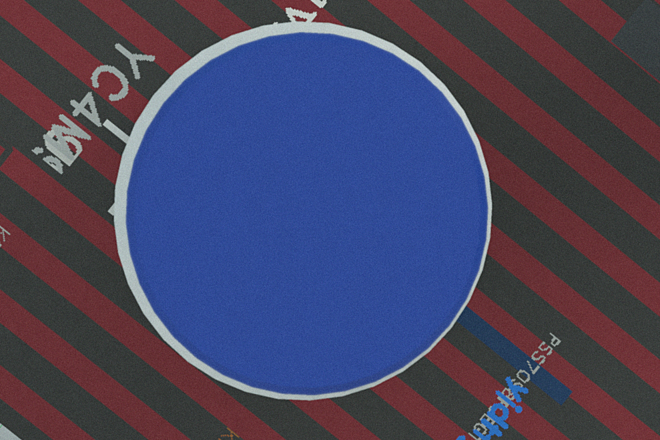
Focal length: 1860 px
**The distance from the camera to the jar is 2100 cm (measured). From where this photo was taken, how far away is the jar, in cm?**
That 2100 cm doesn't fit this picture. I'd estimate 41.3 cm.

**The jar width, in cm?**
8.7 cm.

